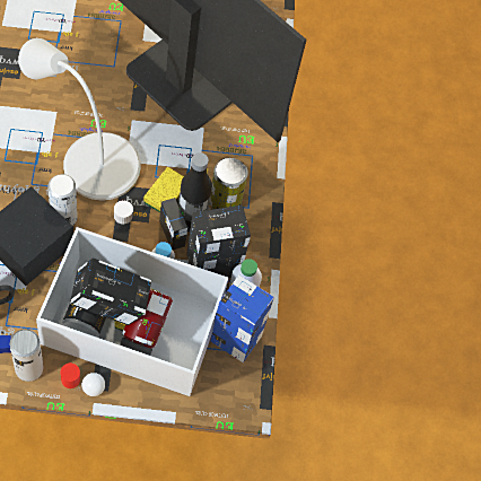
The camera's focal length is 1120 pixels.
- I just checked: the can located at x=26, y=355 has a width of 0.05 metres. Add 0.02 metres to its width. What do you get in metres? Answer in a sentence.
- It works out to 0.07 metres.
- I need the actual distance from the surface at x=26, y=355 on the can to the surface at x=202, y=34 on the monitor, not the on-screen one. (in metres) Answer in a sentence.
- I get 0.7 metres.
